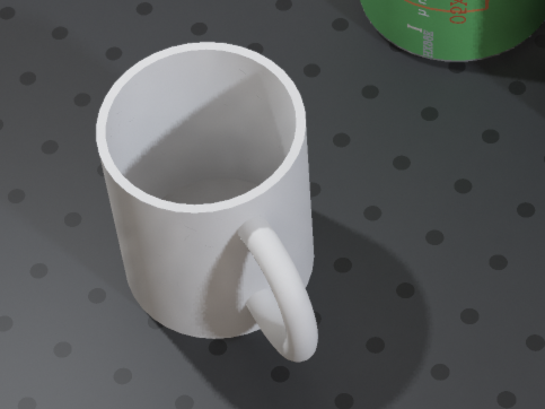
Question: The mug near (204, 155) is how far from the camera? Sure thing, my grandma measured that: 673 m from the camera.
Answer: Roughly 673 mm. The 673 m figure must have the wrong number or unit.

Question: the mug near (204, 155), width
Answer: Close to 64 mm.

